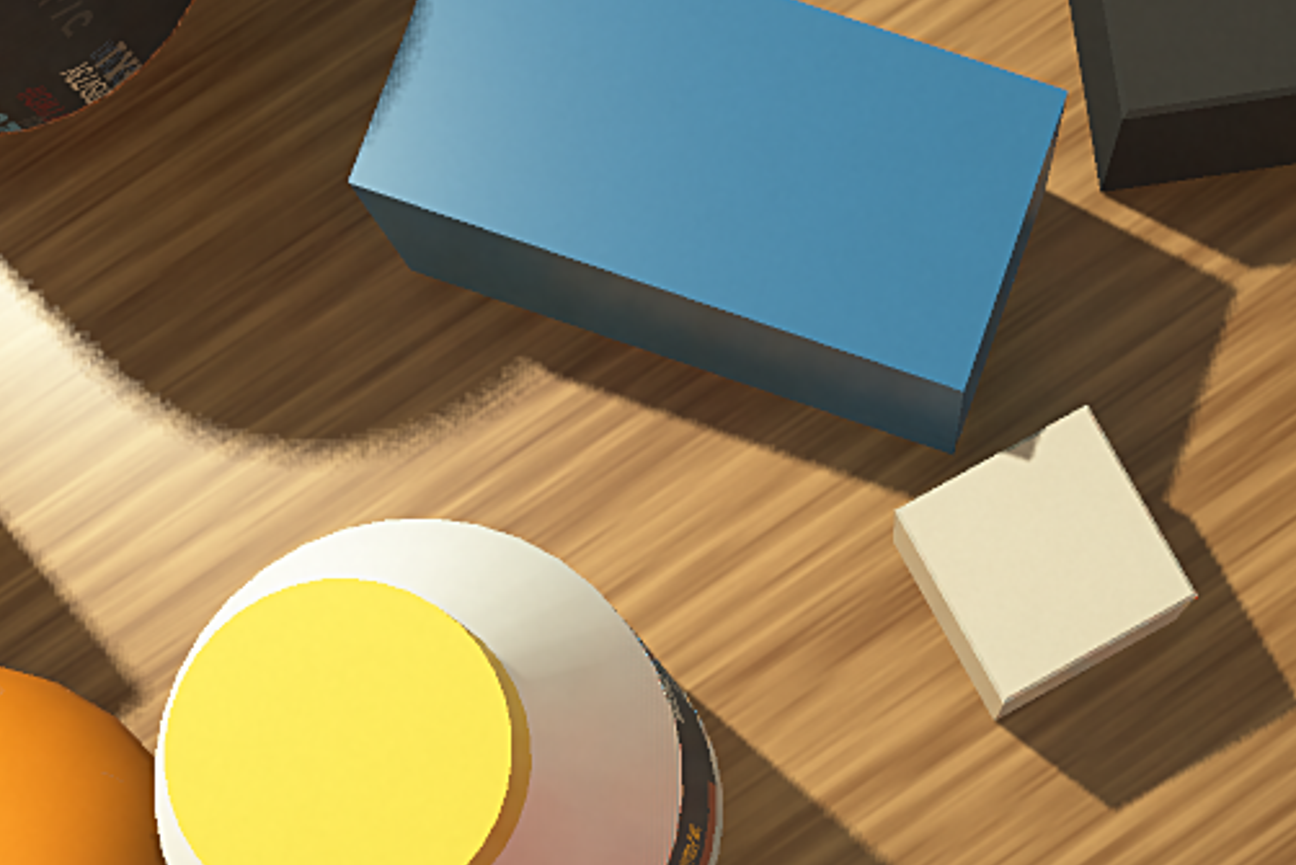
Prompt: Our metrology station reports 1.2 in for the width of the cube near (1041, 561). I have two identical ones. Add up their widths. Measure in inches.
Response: 2.4 in.

